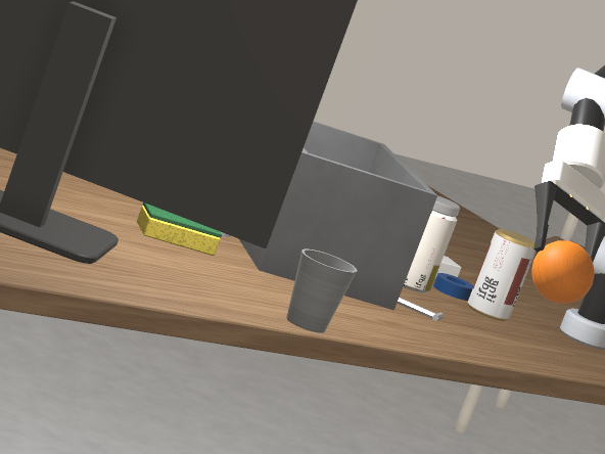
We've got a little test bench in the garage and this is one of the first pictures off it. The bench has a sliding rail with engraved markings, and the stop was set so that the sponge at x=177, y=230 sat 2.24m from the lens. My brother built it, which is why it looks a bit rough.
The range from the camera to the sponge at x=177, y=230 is 2.24m.
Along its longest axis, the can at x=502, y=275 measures 0.11m.
